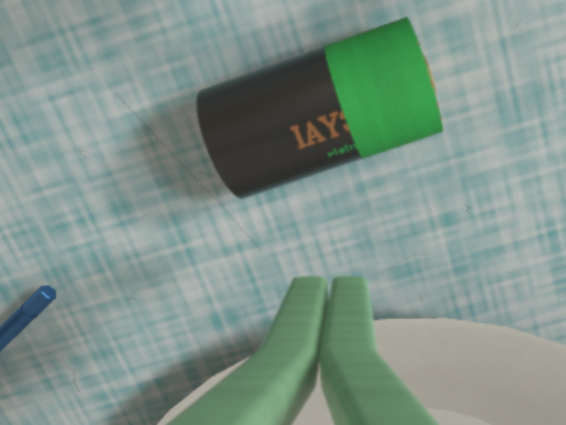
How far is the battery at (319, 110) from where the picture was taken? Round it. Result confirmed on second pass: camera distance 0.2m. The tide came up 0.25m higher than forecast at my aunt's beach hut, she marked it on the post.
0.2m
